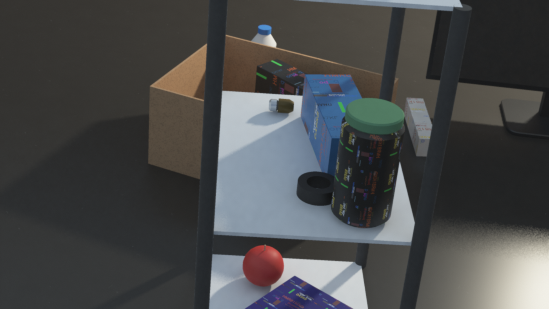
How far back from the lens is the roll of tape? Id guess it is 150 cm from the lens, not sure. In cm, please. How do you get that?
Real size ≈ 4.7 cm
Edges: (297, 186), (332, 190)
Size in pixels = √((332 − 297)² + (190 − 186)²) = 35 px
Focal length ≈ 1020 px
Depth = focal length × real size ÷ size in pixels = 1020 × 4.7 ÷ 35 = 137.0 cm
